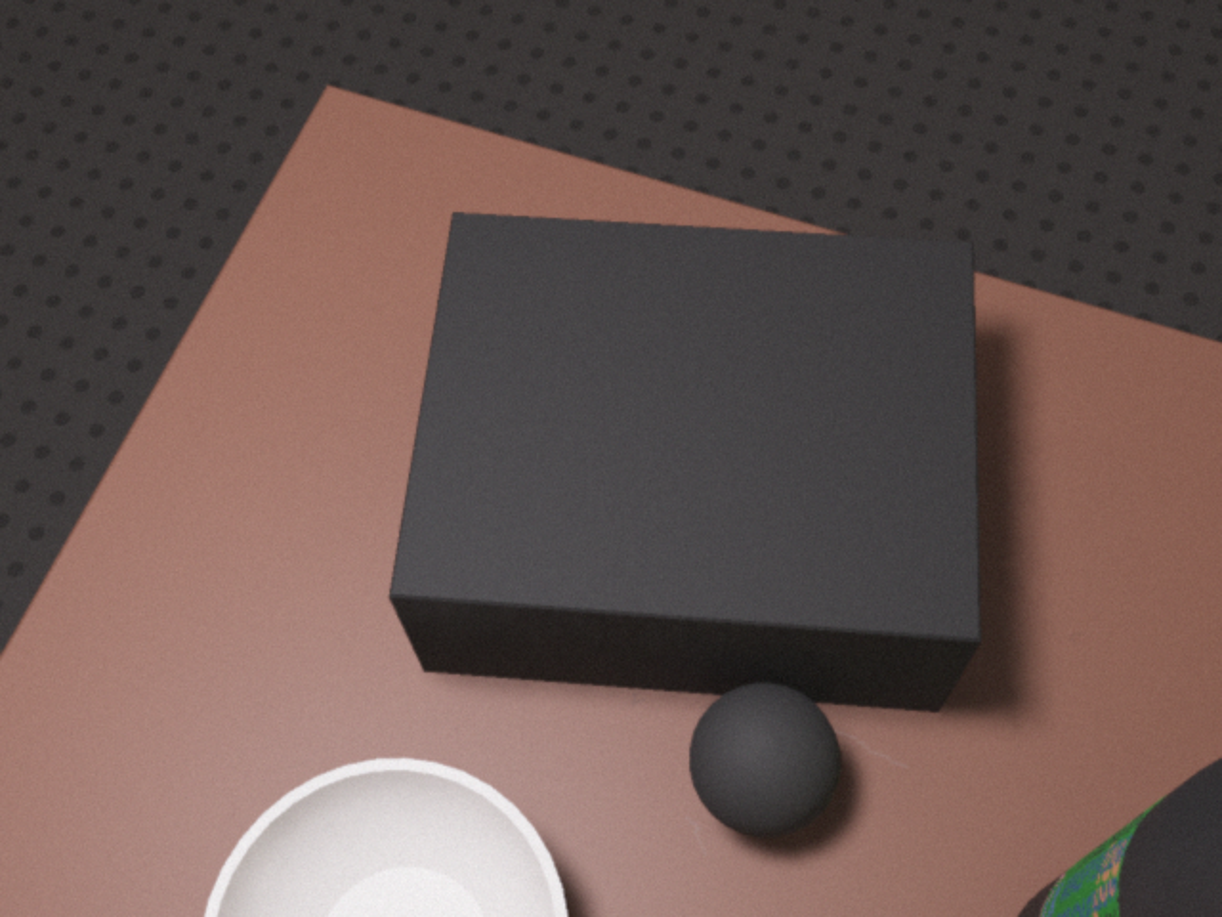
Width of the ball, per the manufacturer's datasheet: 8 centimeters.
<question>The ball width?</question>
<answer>The width across the ball works out to 8 centimeters.</answer>
